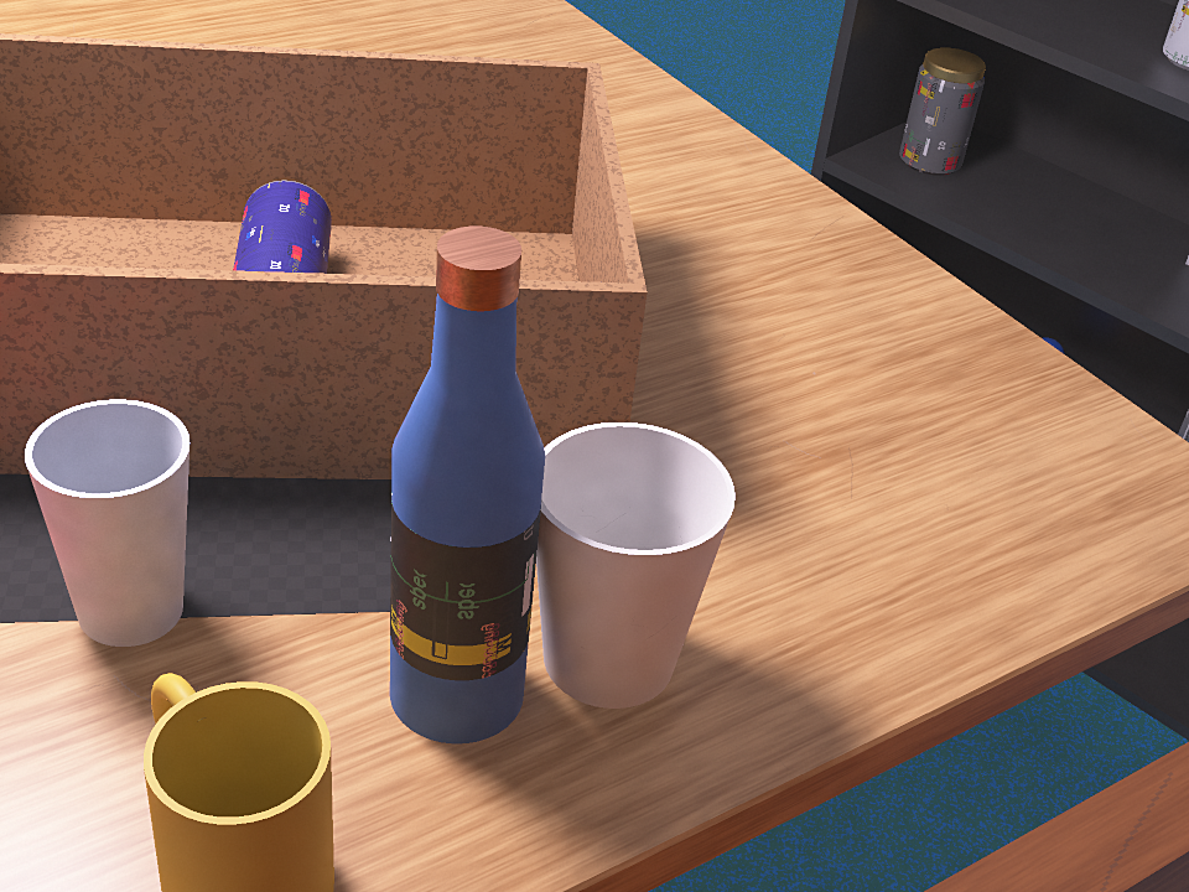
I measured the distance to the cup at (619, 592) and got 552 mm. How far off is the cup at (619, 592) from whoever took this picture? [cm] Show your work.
Depth ≈ 55.2 cm (given)
So the depth is 55.2 cm.
